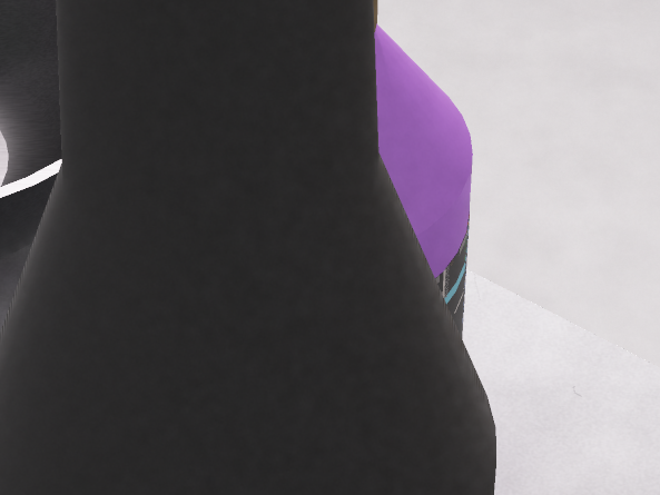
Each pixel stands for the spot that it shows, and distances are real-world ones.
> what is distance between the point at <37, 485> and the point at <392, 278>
4.3 cm
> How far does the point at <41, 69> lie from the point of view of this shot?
51.1 cm
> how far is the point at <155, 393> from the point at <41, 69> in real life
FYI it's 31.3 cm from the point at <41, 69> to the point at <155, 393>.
31.3 cm
